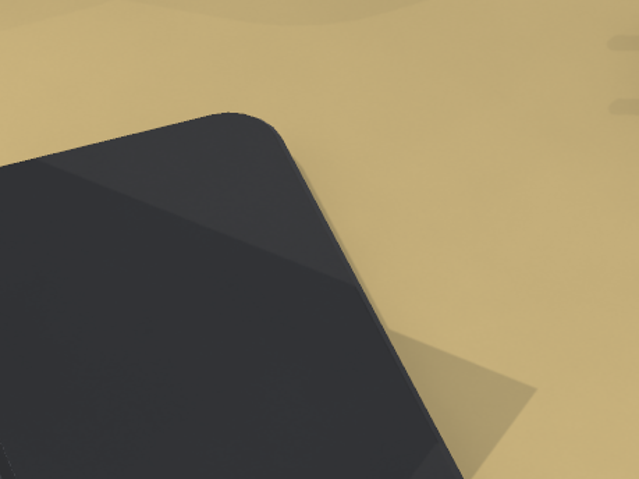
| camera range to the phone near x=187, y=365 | 0.69 m |
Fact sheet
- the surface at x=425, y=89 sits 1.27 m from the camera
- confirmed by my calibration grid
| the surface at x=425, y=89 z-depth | 1.27 m |
